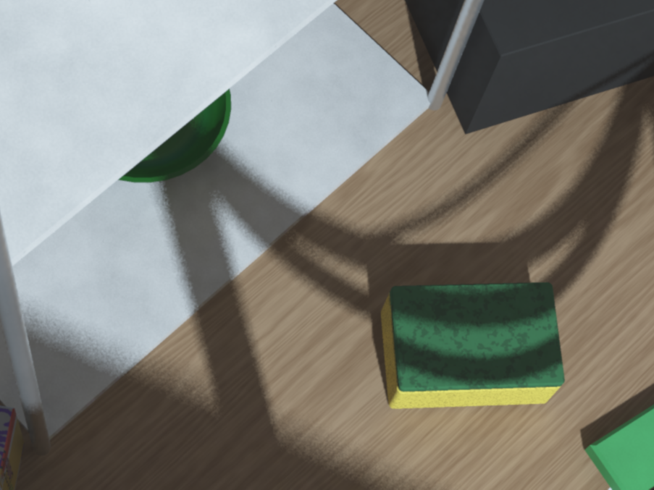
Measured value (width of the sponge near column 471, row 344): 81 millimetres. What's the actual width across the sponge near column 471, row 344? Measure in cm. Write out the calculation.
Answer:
Real size ≈ 8.1 cm (from the question)
So the width is 8.1 cm.
